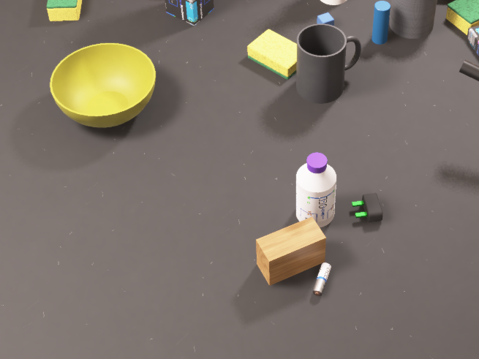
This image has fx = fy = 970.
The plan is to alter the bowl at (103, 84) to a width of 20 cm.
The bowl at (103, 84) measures 17 cm across.
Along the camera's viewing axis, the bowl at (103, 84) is 171 cm out.
